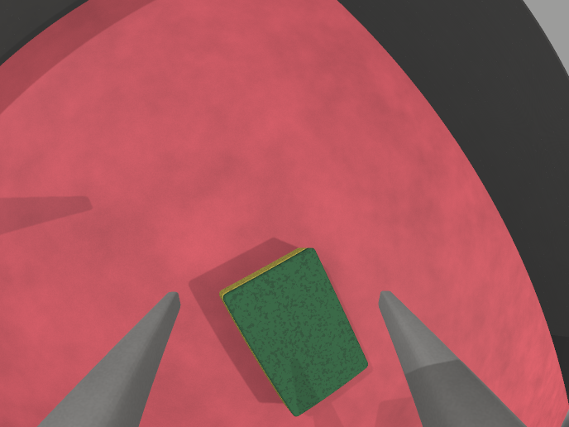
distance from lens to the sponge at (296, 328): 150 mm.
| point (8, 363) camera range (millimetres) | 108 |
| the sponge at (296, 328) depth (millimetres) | 150 |
